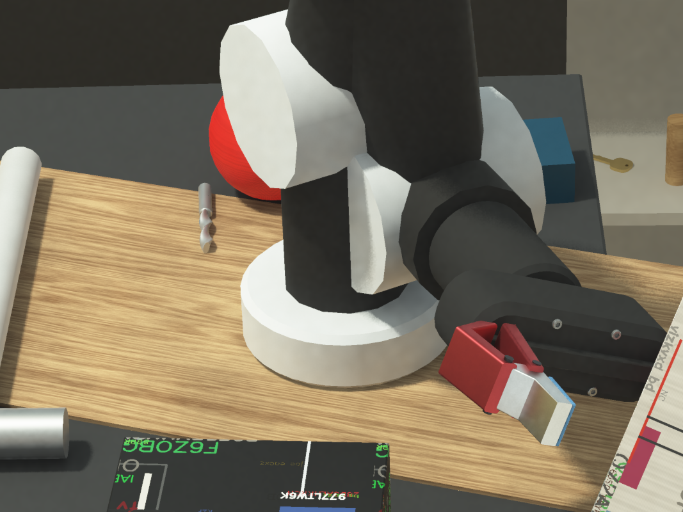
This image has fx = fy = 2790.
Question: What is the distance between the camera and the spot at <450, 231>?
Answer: 1.4 metres

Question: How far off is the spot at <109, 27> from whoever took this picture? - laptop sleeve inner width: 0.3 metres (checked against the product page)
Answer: 2.1 metres

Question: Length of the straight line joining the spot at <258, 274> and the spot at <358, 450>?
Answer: 0.2 metres

